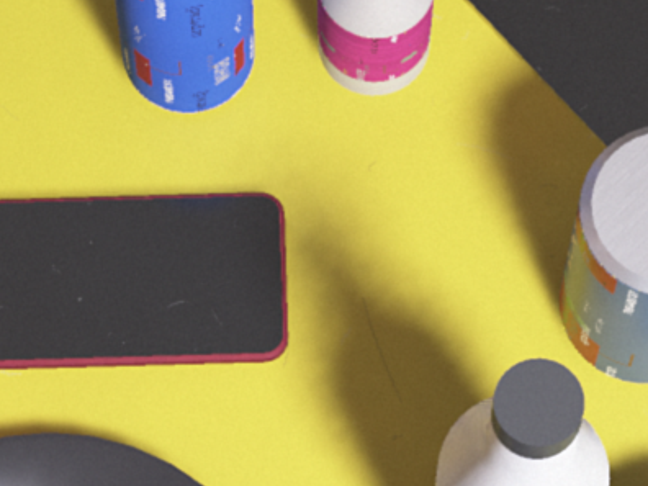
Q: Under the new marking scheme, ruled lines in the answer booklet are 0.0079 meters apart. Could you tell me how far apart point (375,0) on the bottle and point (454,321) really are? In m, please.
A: I'd say 0.14 meters.
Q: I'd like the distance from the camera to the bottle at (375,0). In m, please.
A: Maybe 1.41 meters.
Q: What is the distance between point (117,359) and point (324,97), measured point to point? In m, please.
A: ~0.14 meters
